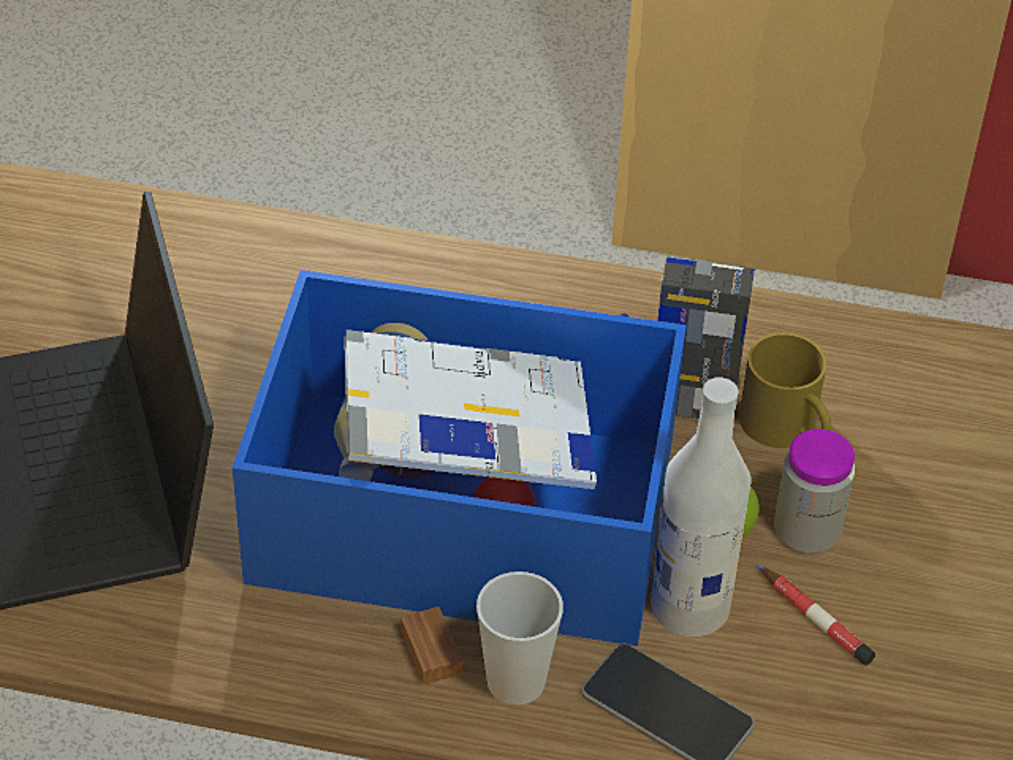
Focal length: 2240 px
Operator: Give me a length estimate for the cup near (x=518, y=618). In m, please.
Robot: 0.12m
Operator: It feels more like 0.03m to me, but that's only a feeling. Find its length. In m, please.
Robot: 0.12m
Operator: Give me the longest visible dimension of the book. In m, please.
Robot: 0.23m
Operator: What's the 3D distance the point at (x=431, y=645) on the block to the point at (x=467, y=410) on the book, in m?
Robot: 0.22m
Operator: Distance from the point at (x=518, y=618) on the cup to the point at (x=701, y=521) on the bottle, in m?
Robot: 0.2m
